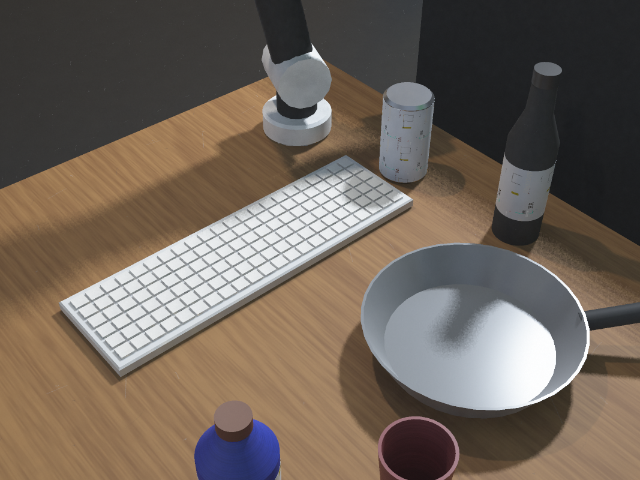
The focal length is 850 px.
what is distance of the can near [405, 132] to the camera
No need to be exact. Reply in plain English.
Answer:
It's about 1.08 m away.
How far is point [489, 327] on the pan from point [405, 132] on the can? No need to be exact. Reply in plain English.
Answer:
roughly 0.29 m
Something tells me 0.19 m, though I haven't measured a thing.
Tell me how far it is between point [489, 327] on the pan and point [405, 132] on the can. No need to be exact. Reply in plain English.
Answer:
It's about 0.29 m.
